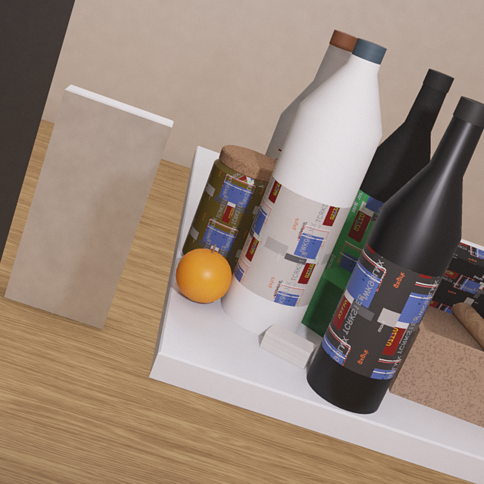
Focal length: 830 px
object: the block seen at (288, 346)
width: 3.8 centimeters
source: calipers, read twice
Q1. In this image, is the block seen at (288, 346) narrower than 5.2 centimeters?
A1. Yes.

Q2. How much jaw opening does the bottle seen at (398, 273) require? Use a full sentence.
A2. The span of the bottle seen at (398, 273) from edge to edge is 9.5 centimeters.

